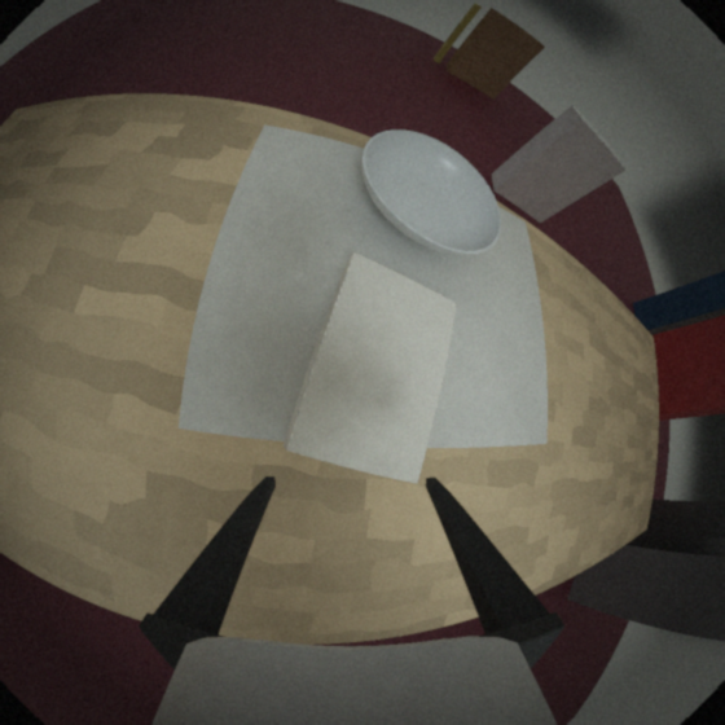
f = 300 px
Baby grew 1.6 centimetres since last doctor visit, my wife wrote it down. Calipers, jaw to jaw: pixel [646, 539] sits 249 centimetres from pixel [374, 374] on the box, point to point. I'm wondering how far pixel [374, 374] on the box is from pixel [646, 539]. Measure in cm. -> 249 centimetres
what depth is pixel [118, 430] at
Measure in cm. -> approx. 19.6 centimetres
